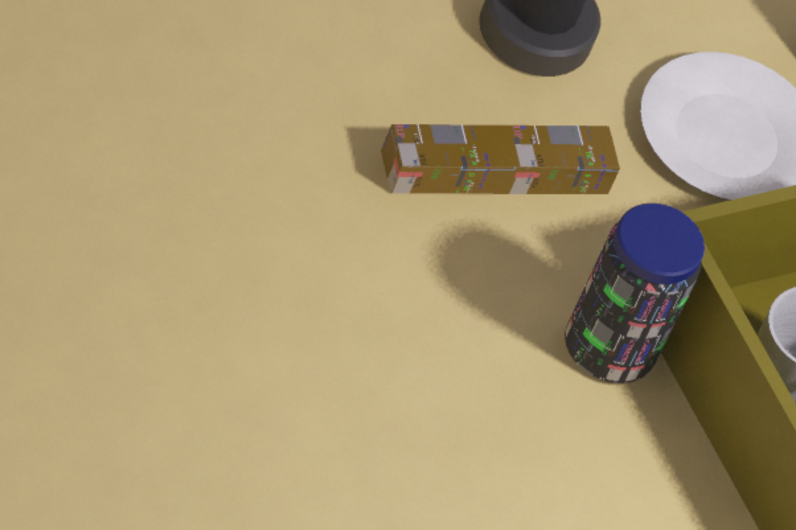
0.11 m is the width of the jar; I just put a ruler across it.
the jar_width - 0.11 m.
